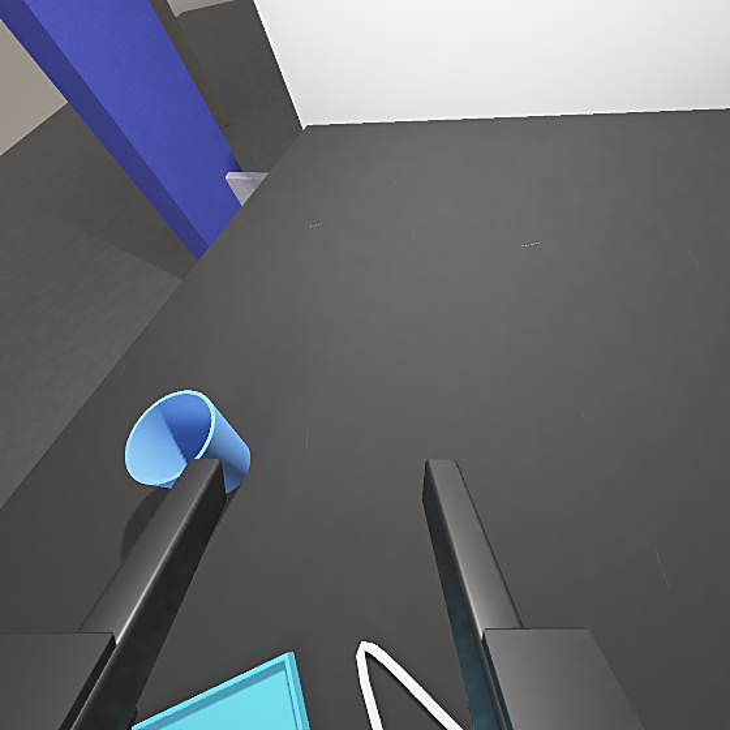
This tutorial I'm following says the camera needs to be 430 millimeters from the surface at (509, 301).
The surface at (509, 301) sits 386 millimeters from the camera.
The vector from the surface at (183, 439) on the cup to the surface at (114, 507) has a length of 104 millimeters.
